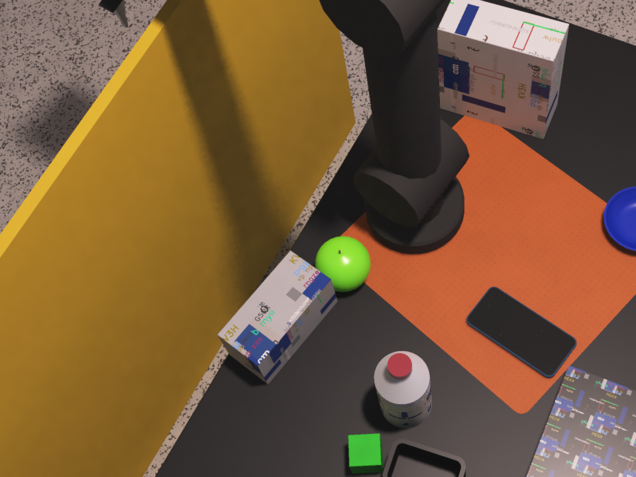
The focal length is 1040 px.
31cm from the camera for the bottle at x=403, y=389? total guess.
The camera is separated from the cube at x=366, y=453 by 133cm.
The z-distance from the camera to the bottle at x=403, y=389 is 127cm.
